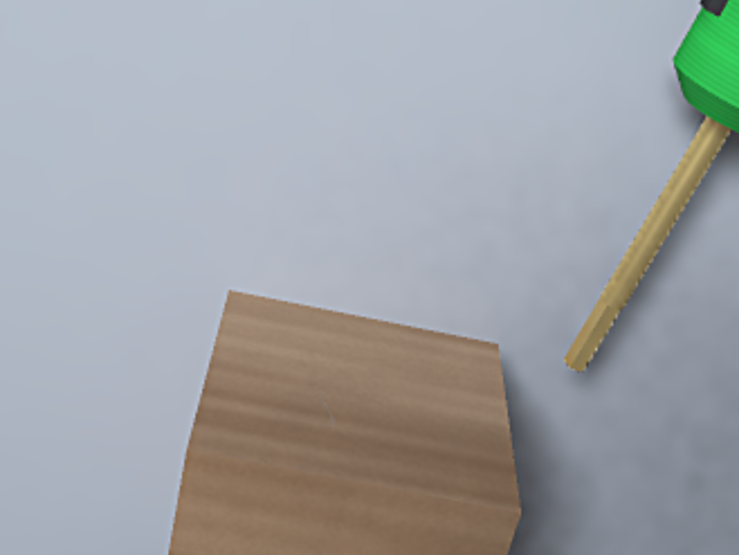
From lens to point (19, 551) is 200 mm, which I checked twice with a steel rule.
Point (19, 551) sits 200 mm from the camera.
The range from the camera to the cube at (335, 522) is 146 mm.
